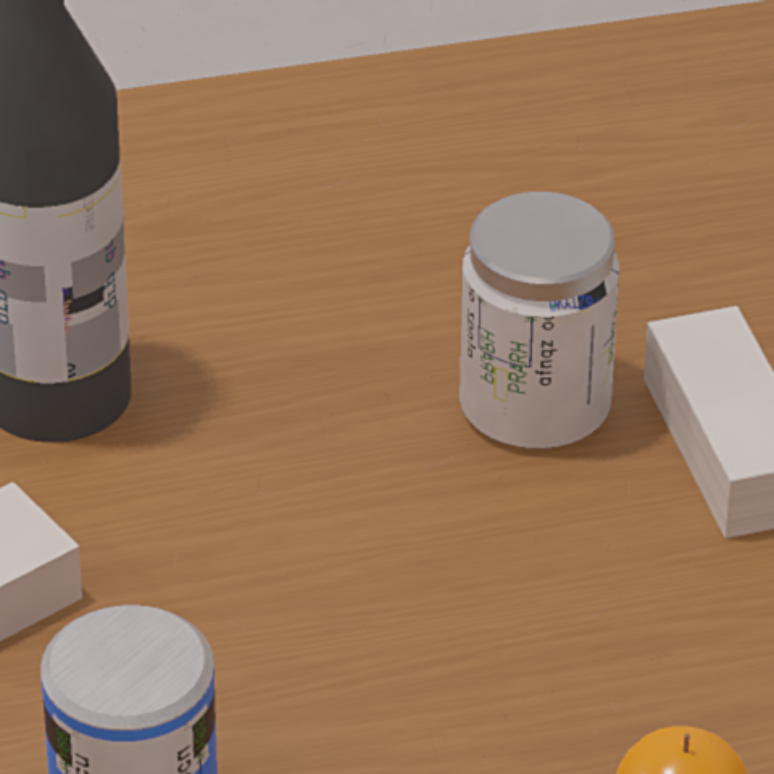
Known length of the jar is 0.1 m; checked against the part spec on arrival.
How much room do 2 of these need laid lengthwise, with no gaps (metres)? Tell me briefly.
Going by the figure you gave, it's 0.2 m.
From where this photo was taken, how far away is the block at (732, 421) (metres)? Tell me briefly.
The depth of the block at (732, 421) is 1.47 m.
